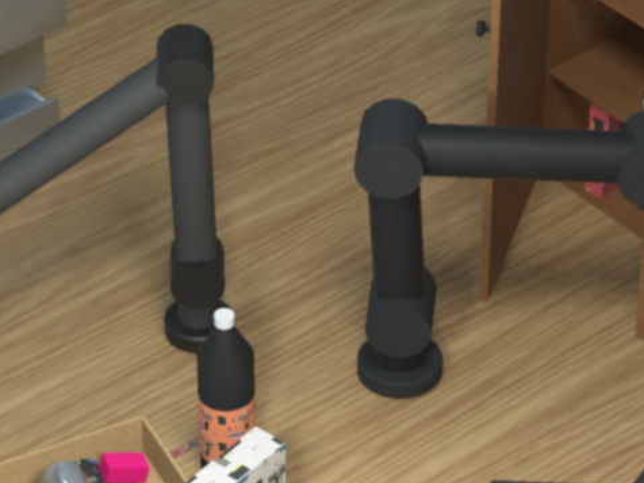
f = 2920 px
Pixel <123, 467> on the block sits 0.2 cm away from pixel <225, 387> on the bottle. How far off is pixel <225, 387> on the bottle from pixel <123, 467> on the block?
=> It looks closer to 0.2 m, so I'd double-check that 0.2 cm.
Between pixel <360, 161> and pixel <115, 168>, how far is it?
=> 0.87 m
